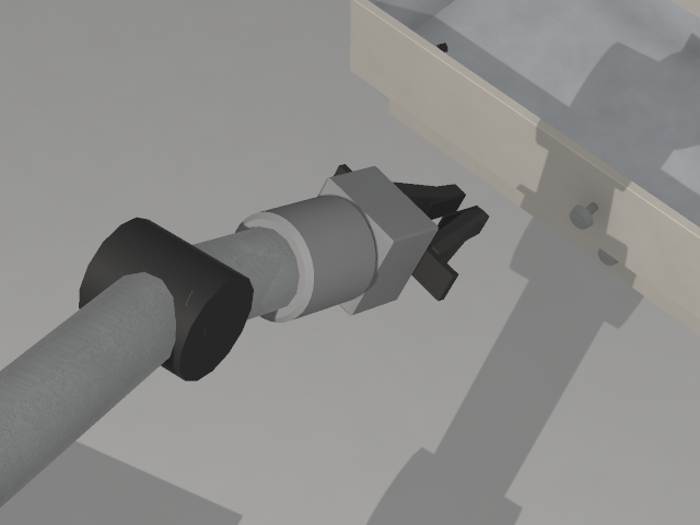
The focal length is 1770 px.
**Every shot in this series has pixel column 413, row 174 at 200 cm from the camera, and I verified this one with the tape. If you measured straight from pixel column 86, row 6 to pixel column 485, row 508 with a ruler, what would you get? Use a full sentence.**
The distance from pixel column 86, row 6 to pixel column 485, row 508 is 83.2 cm.

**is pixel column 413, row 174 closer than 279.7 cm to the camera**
yes

